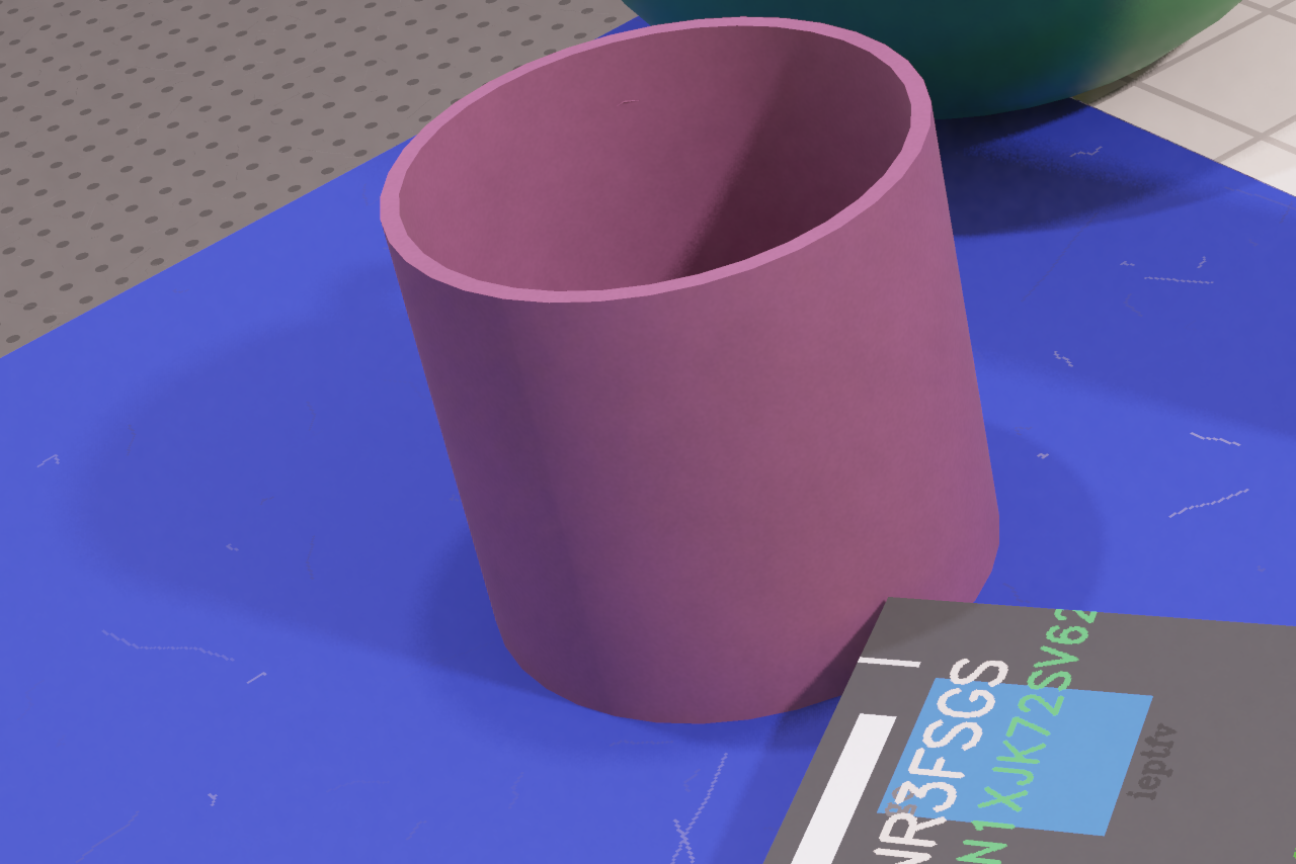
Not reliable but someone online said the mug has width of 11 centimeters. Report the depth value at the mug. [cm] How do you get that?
Actual span ≈ 8.4 cm
Edges: (445, 446), (963, 297)
Span in pixels = √((963 - 445)² + (446 - 297)²) = 539 px
Focal length ≈ 2960 px
Distance = focal length × actual span / span in pixels = 2960 × 8.4 / 539 = 46.1 cm
